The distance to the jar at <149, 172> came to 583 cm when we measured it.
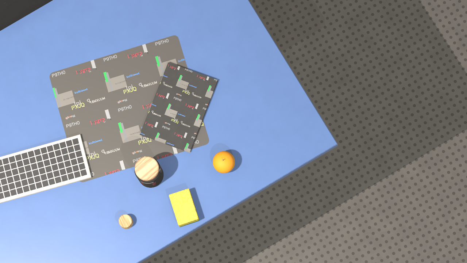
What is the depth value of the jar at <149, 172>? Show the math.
Distance = 583.0 cm (from the question)
So the depth is 583.0 cm.
